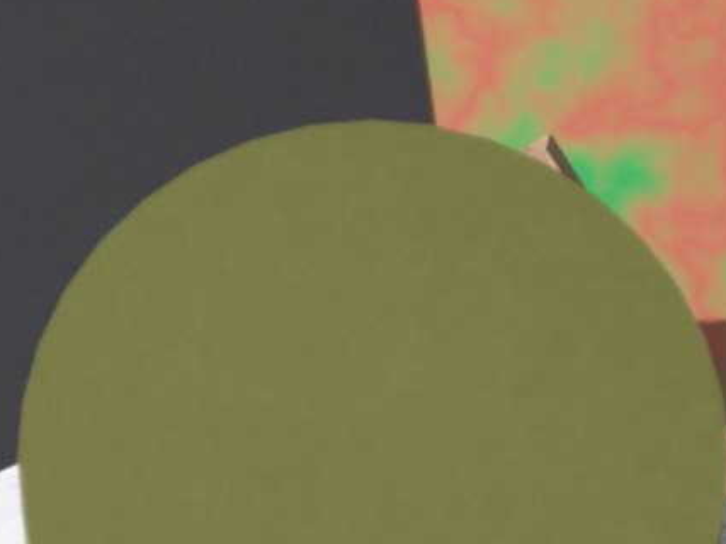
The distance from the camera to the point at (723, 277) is 71.2 cm.
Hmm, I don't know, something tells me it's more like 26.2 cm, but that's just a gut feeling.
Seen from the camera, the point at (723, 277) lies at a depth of 71.2 cm.
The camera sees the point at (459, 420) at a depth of 39.4 cm.
